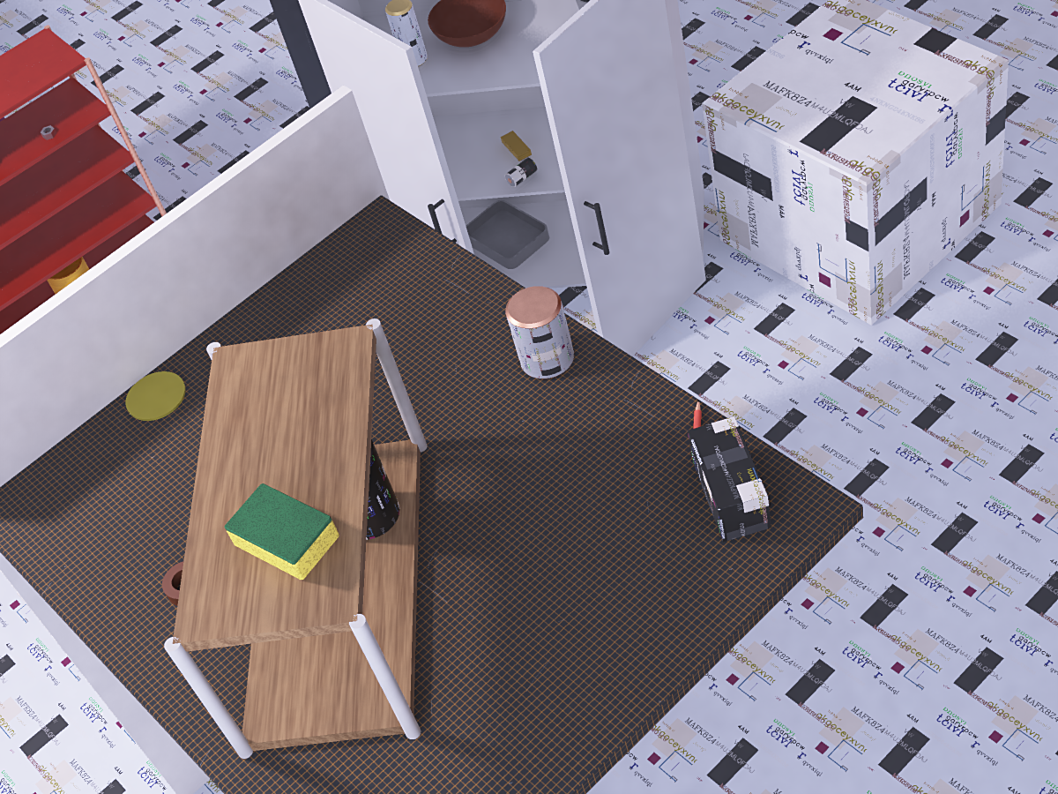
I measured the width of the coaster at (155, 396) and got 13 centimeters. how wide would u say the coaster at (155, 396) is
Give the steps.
Physical size = 13.0 cm (your figure)
There's nothing to calculate: the width is 13.0 cm.
